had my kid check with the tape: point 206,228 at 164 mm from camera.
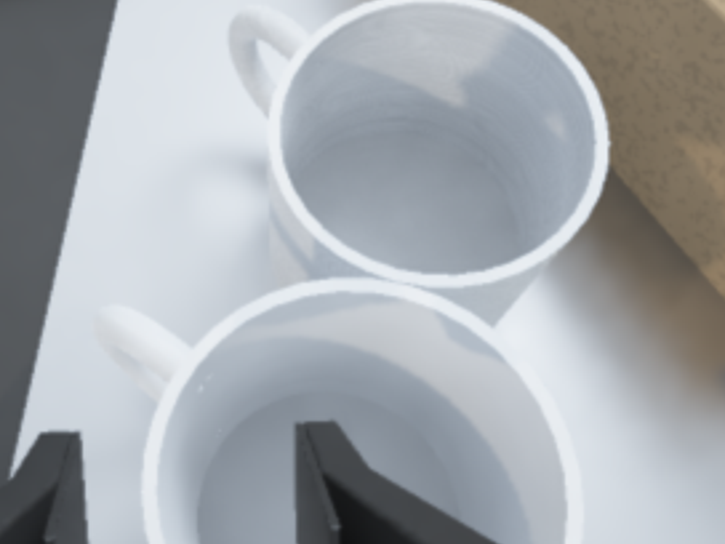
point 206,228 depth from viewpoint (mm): 164
